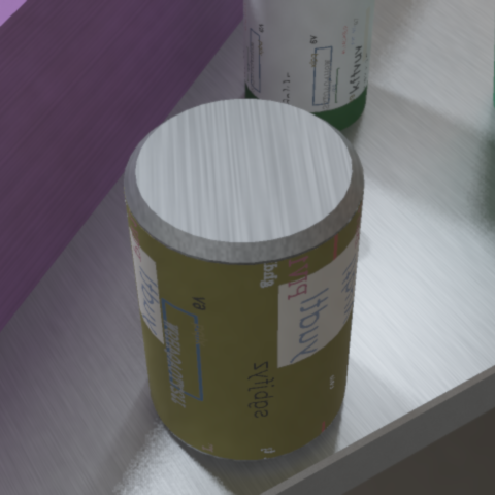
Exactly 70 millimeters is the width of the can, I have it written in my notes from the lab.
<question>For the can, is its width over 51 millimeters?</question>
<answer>Yes</answer>
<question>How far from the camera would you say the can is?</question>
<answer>306 millimeters</answer>
